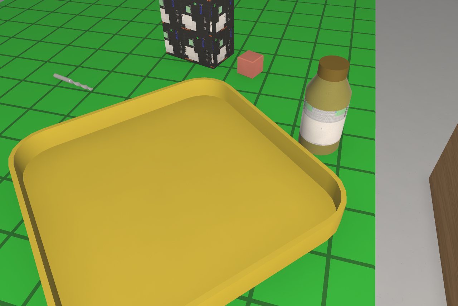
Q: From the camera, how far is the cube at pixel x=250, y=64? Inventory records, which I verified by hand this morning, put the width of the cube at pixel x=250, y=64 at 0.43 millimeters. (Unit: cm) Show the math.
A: 0.43 millimeters can't be right, so I'll go by the picture.
Actual span ≈ 4.1 cm
Opposite edges: (237, 59), (262, 68)
Span in pixels = √((262 - 237)² + (68 - 59)²) = 27 px
Focal length ≈ 370 px
Depth = focal length · actual span / span in pixels = 370 · 4.1 / 27 = 56.2 cm
